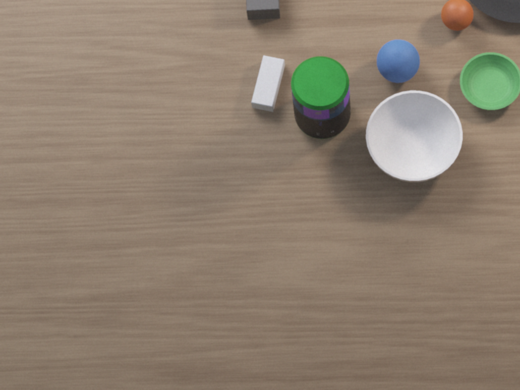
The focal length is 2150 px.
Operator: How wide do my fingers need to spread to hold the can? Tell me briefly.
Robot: The width of the can is 0.07 m.
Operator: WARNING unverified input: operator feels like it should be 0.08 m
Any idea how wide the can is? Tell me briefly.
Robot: In reality, the can is 0.07 m wide.
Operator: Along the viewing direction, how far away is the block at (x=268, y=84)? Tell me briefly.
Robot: The camera sees the block at (x=268, y=84) at a depth of 2.82 m.
